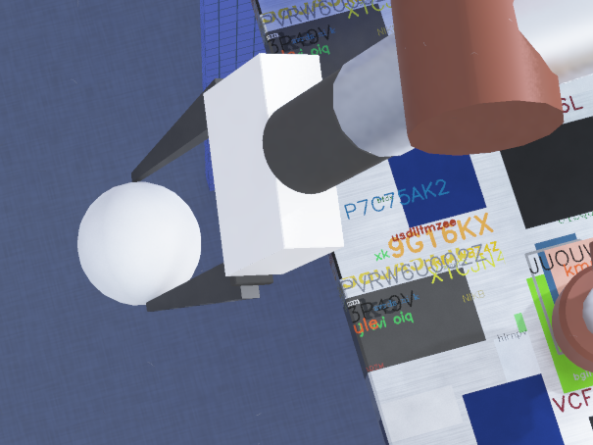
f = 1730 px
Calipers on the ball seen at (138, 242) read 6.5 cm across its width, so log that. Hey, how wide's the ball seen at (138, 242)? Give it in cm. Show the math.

True size ≈ 6.5 cm (from the question)
There's nothing to calculate: the width is 6.5 cm.
